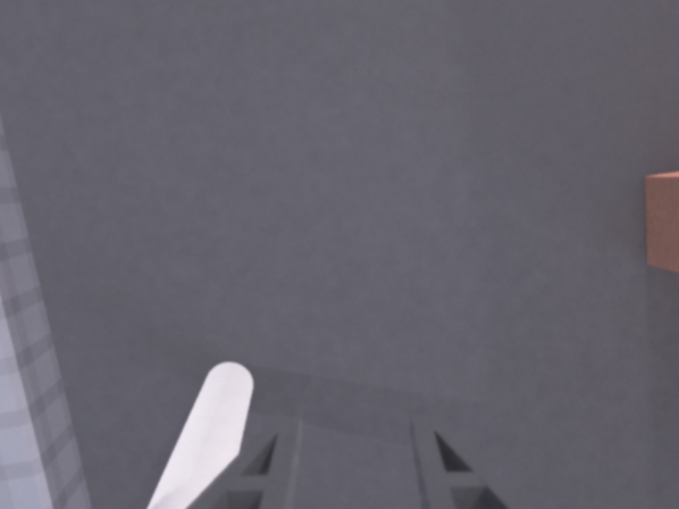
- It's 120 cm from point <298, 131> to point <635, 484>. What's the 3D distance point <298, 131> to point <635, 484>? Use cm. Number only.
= 120
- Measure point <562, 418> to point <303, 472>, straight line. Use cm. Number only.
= 64
